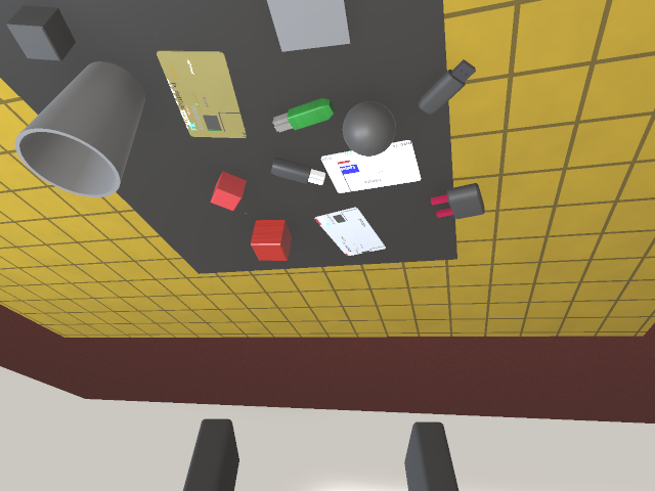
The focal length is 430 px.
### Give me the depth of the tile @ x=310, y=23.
Seen from the camera, the tile @ x=310, y=23 lies at a depth of 29.3 centimetres.

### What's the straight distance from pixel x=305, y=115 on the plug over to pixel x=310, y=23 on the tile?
From pixel x=305, y=115 on the plug to pixel x=310, y=23 on the tile it is 7.5 centimetres.

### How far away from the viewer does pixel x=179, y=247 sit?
The depth of pixel x=179, y=247 is 57.4 centimetres.

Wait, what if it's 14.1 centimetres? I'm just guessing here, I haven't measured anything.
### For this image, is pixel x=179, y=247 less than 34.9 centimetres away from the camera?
No.

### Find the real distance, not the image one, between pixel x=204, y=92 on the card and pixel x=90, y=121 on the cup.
The straight-line distance between pixel x=204, y=92 on the card and pixel x=90, y=121 on the cup is 9.4 centimetres.

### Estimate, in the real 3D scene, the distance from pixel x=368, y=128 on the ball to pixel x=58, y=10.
The Euclidean distance from pixel x=368, y=128 on the ball to pixel x=58, y=10 measures 23.9 centimetres.

